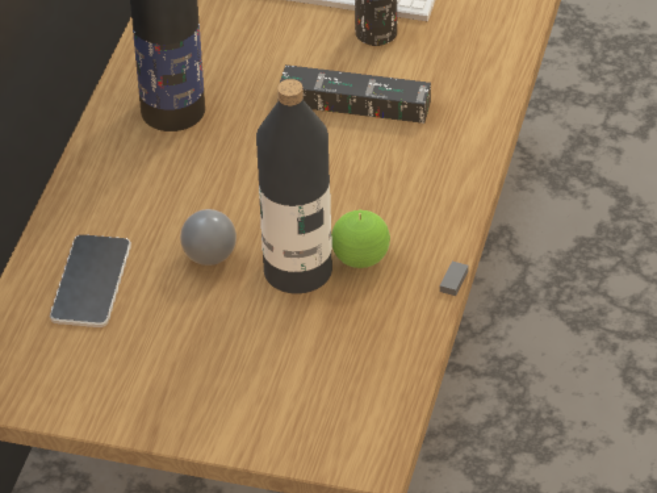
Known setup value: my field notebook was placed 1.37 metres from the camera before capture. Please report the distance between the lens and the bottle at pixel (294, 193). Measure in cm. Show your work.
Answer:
Physical span ≈ 8.5 cm
Edge pixels: (259, 188), (329, 185)
Span in the image = sqrt((329 - 259)^2 + (188 - 185)^2) = 70 px
Focal length ≈ 2610 px
Depth = focal length * physical span / span in the image = 2610 * 8.5 / 70 = 316.9 cm
